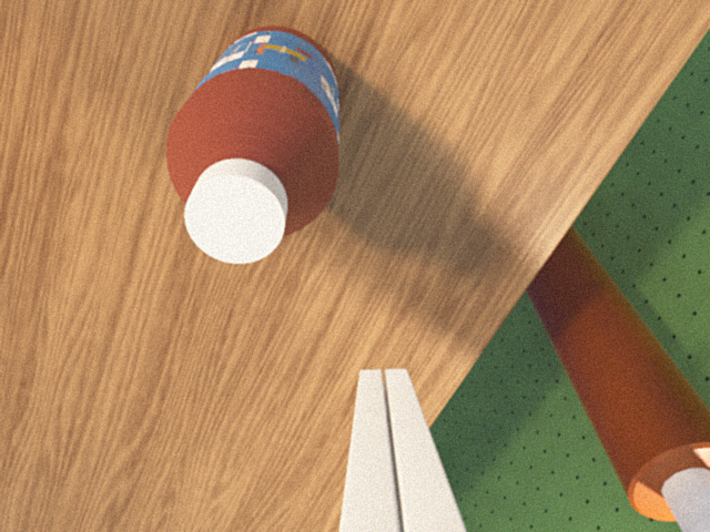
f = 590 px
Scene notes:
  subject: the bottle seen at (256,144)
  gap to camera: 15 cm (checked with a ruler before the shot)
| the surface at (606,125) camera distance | 25 cm |
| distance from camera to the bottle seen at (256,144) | 15 cm |
